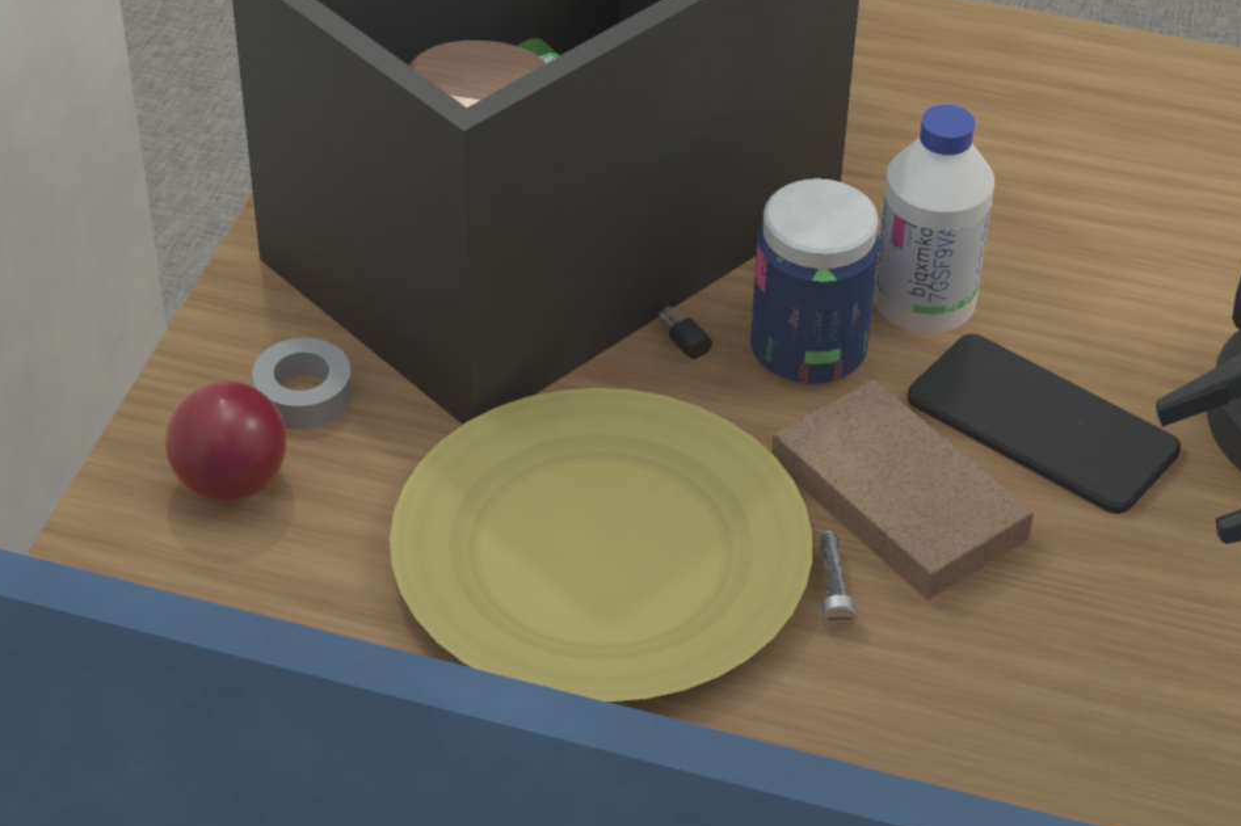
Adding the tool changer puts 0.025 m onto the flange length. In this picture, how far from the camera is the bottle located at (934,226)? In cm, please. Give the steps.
Real size ~ 6.0 cm
Edge pixels: (883, 212), (987, 225)
Size in the image = sqrt((987 - 883)**2 + (225 - 212)**2) = 105 px
Focal length ~ 2620 px
Depth = focal length * real size / size in the image = 2620 * 6.0 / 105 = 149.7 cm
